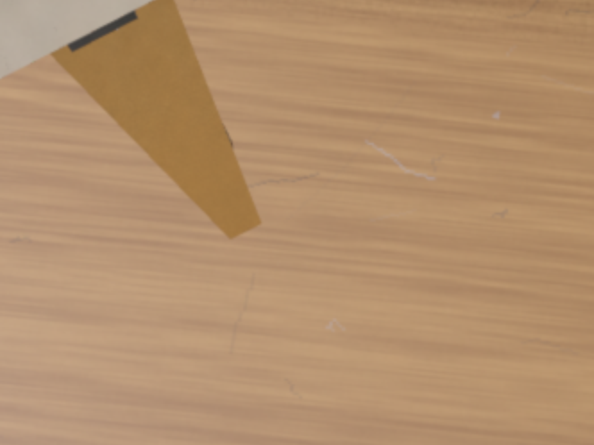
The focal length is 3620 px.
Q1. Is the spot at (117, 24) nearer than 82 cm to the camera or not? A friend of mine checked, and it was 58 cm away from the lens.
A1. yes

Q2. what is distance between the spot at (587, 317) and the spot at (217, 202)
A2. 20.7 cm

